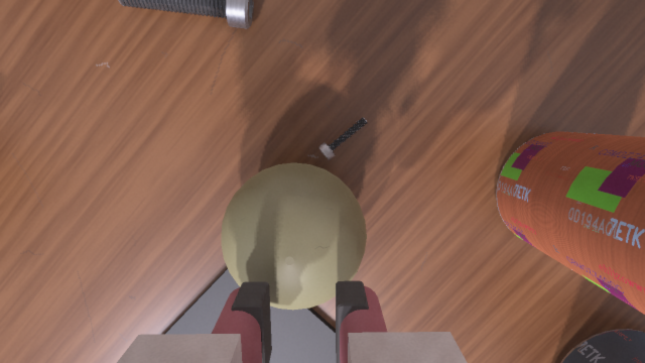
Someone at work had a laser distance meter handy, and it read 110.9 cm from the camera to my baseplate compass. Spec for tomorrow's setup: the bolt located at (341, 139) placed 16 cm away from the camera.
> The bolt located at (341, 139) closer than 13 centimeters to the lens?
No
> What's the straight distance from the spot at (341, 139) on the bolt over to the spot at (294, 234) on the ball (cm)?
6 centimeters
